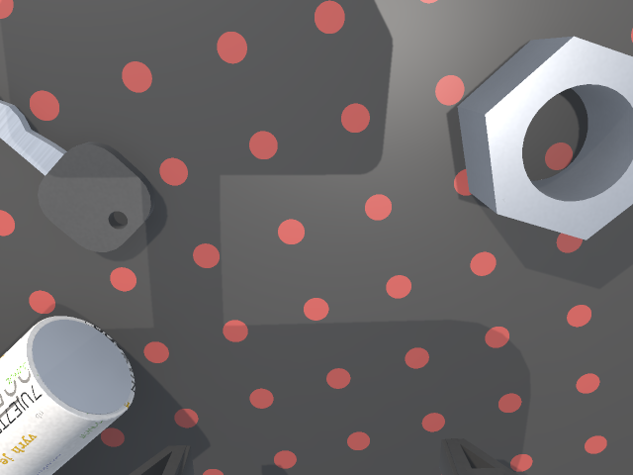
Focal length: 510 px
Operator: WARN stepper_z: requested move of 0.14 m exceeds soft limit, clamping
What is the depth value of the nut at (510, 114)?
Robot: 0.089 m.
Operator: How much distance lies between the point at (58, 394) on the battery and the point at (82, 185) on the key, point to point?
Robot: 0.041 m.
